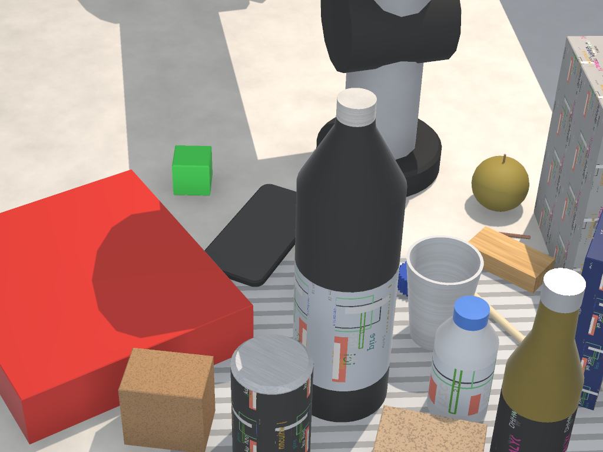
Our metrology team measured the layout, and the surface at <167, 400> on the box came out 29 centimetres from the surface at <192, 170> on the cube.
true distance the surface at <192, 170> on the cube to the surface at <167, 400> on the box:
29 centimetres
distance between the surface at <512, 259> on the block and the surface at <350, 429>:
21.7 centimetres
